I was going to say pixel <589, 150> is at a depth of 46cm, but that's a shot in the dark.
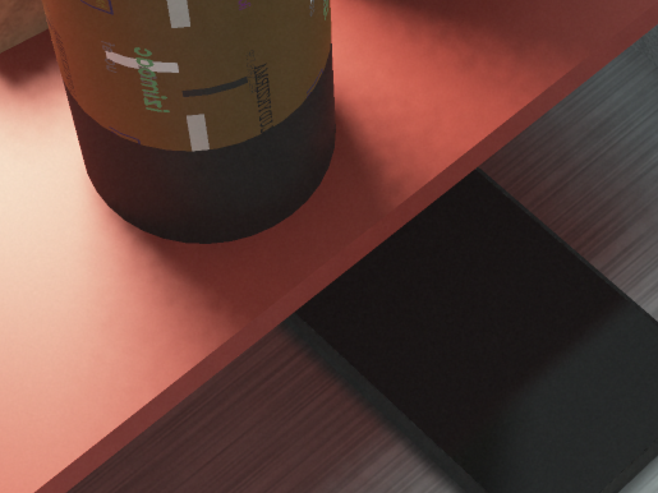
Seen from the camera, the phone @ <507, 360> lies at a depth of 55.1cm.
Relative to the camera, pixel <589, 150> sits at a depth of 59.3cm.
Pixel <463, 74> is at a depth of 49cm.
